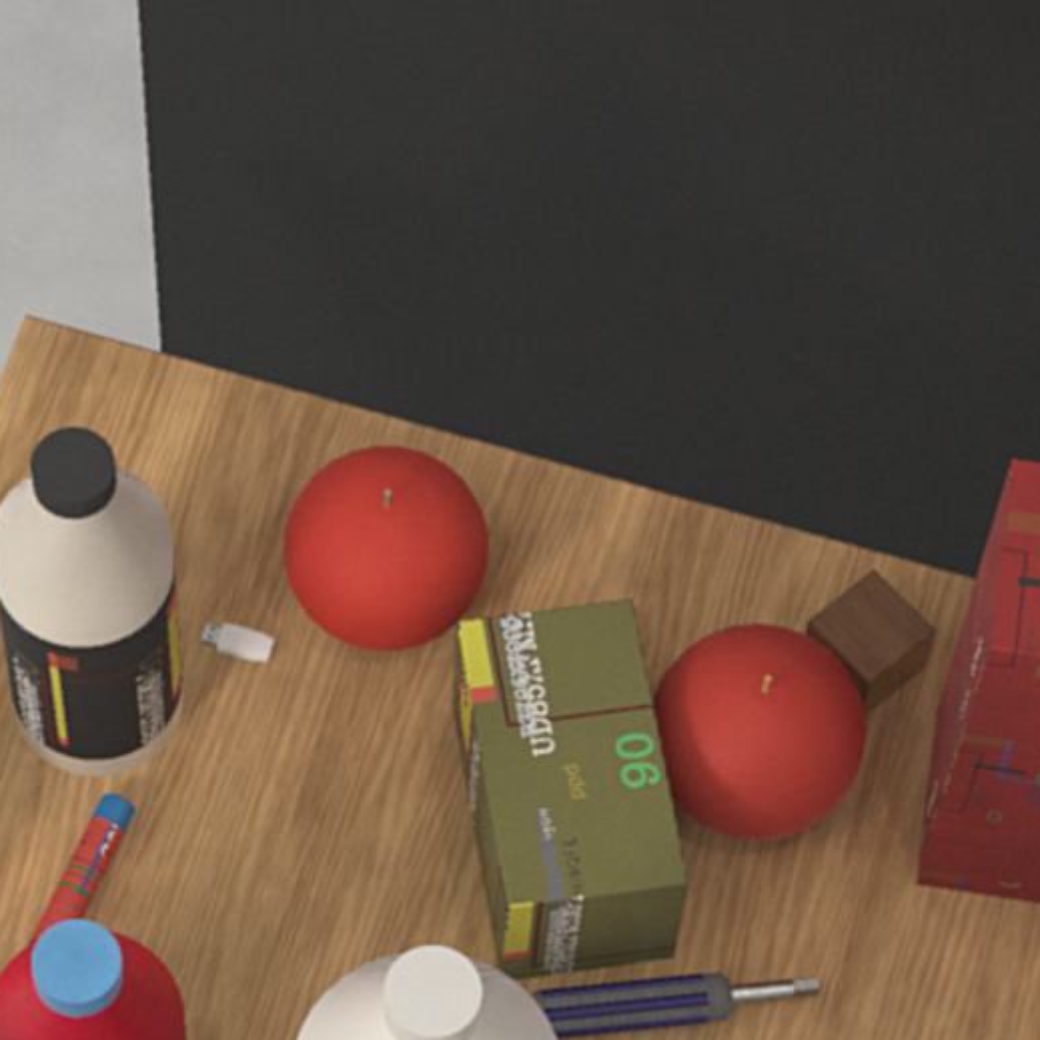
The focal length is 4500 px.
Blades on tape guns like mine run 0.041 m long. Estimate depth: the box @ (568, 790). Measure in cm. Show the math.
Physical size ≈ 7.4 cm
Edges: (469, 807), (667, 772)
Apparent size = √((667 - 469)² + (807 - 772)²) = 201 px
Distance = focal length × physical size / apparent size = 4500 × 7.4 / 201 = 165.7 cm
